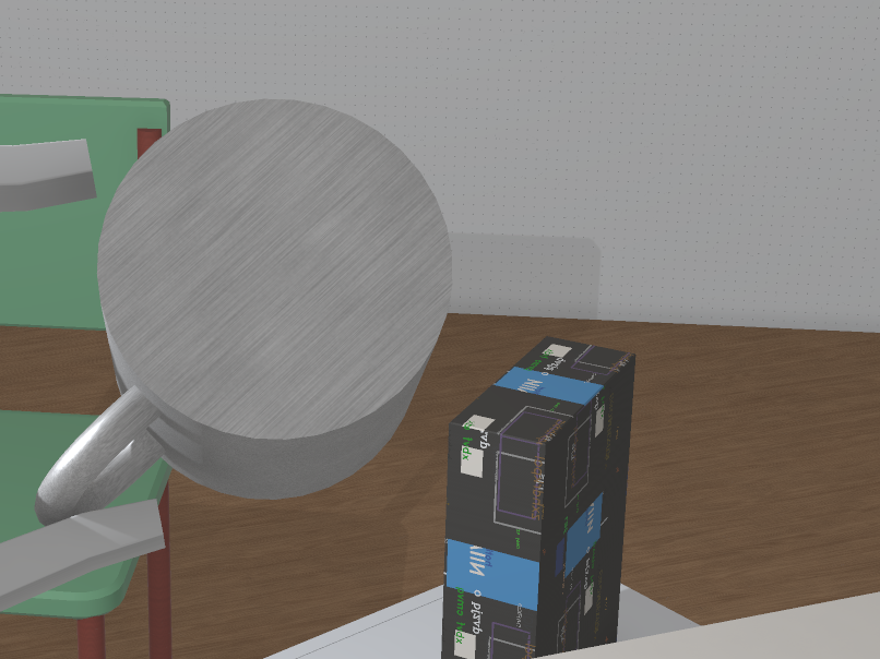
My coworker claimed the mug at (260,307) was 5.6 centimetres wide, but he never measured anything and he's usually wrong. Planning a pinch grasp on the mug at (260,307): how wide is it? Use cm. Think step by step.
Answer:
Depth ≈ 45.9 cm
Endpoints: (100, 295), (421, 374)
Size in the image = √((421 − 100)² + (374 − 295)²) = 331 px
Focal length ≈ 1980 px
Physical size = depth × size in the image / focal length = 45.9 × 331 / 1980 = 7.7 cm
